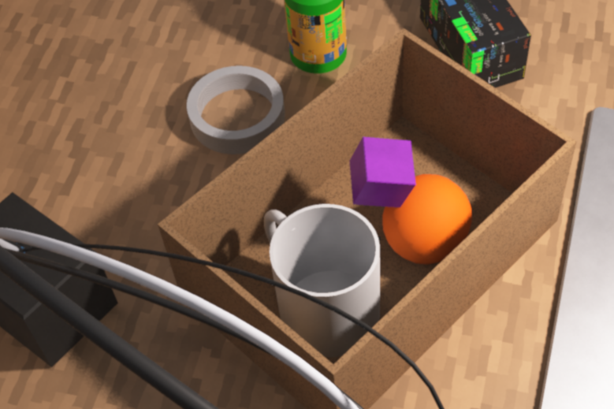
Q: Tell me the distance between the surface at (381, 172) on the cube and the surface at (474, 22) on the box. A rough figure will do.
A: roughly 10 inches
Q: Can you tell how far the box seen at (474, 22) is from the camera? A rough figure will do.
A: 41 inches.
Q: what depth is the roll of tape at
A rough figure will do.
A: Estimated at 43 inches.
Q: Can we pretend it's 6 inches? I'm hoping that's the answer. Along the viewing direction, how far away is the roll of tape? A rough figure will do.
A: I'd estimate 43 inches.
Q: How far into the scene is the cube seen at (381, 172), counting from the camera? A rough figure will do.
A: Maybe 34 inches.
